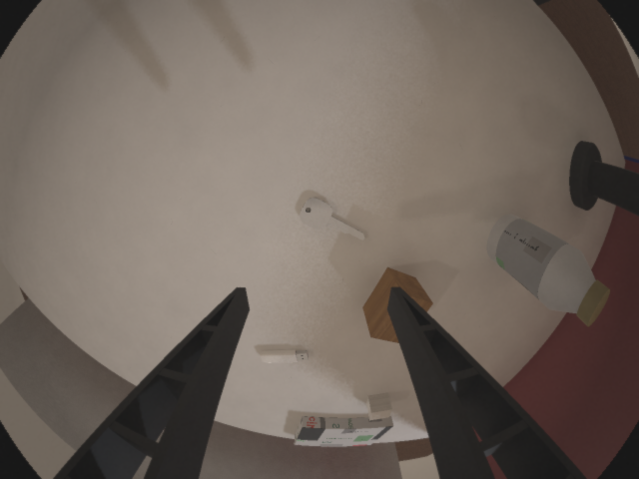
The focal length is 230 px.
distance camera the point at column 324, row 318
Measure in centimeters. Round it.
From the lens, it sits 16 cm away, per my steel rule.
16 cm
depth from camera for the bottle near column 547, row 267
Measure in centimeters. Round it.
about 8 cm
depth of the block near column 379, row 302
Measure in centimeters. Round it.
about 14 cm
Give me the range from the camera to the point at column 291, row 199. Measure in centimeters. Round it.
about 13 cm
